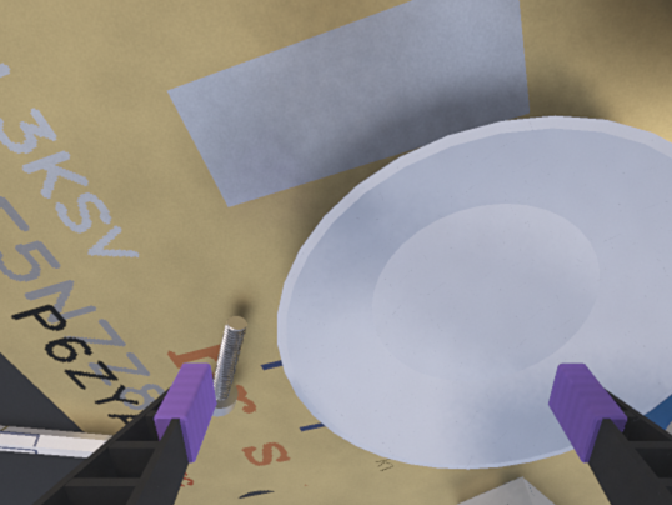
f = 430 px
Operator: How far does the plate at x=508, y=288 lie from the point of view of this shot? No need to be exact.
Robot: ~15 cm
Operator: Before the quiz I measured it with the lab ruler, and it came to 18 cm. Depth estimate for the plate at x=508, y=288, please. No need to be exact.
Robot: 18 cm
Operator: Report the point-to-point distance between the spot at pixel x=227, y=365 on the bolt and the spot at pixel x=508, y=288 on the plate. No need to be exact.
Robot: ~13 cm
